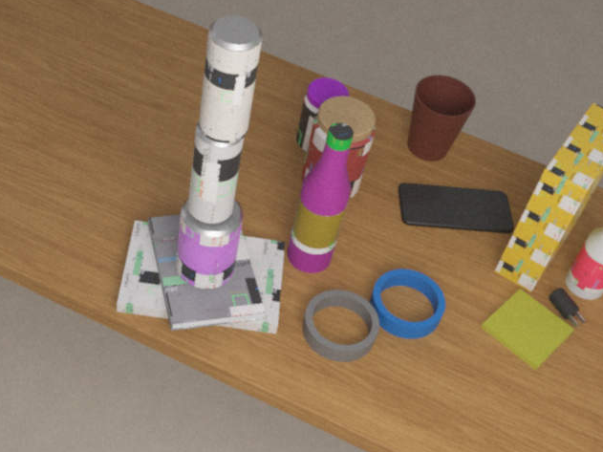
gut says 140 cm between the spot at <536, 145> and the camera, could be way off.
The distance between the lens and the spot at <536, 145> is 258 cm.
